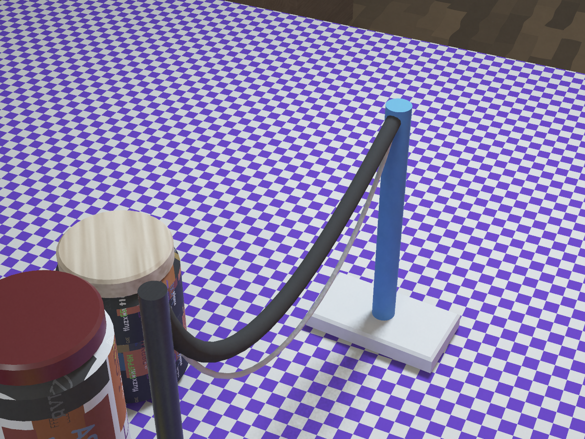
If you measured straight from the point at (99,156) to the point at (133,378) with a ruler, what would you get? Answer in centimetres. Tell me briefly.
roughly 31.4 centimetres
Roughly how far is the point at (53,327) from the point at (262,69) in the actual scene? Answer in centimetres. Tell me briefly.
The distance is about 57.1 centimetres.
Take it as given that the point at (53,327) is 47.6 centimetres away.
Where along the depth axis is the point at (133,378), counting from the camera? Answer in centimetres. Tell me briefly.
60.2 centimetres from the camera.
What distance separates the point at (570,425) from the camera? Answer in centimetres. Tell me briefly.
That's 60.7 centimetres.
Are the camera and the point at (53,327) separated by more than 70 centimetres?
No.
